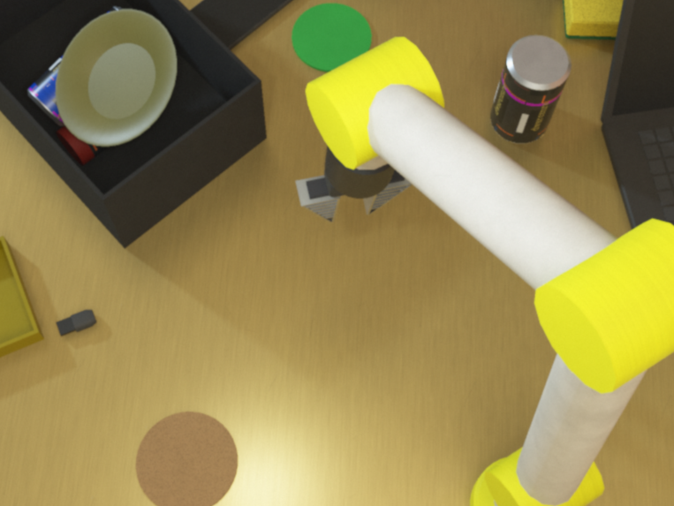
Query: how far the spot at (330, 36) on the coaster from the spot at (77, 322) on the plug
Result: 43.8 cm.
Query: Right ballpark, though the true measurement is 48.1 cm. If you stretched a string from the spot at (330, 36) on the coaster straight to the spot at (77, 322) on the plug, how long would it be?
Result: 48.1 cm.
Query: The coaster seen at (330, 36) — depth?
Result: 132.5 cm.
